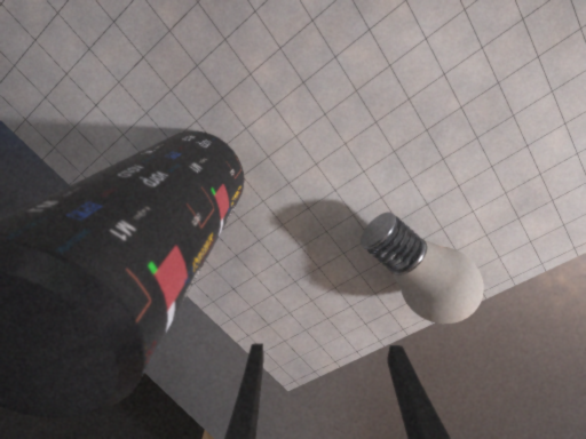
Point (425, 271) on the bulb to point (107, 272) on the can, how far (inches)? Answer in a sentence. In the real scene, point (425, 271) on the bulb and point (107, 272) on the can are separated by 6 inches, point to point.
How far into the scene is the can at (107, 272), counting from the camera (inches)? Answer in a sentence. Relative to the camera, the can at (107, 272) sits at a depth of 3 inches.
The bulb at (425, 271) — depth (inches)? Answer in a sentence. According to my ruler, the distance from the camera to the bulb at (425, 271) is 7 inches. The z-distance from the camera to the bulb at (425, 271) is 7 inches.
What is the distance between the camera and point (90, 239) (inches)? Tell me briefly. The camera sees point (90, 239) at a depth of 3 inches.
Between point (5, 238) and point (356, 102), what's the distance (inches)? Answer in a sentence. In the real scene, point (5, 238) and point (356, 102) are separated by 6 inches, point to point.
